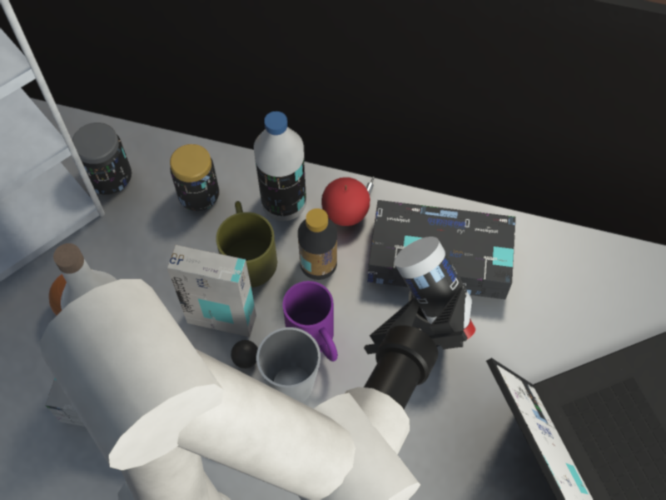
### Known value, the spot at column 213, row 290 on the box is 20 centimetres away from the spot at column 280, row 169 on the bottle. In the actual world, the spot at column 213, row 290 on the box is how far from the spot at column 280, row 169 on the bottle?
20 centimetres, as you mentioned.

